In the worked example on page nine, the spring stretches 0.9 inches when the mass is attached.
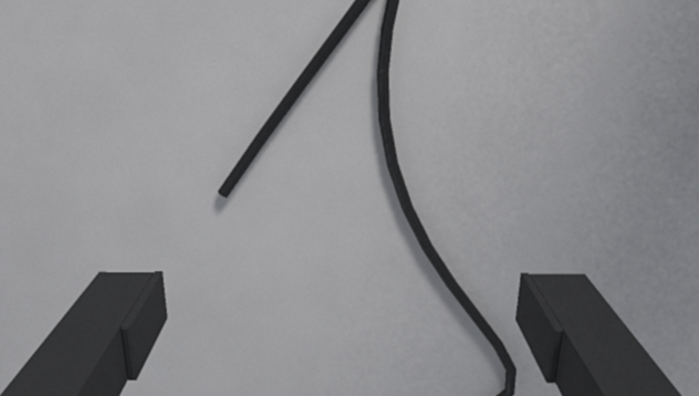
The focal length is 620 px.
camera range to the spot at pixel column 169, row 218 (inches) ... 7.3
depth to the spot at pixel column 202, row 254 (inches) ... 7.4
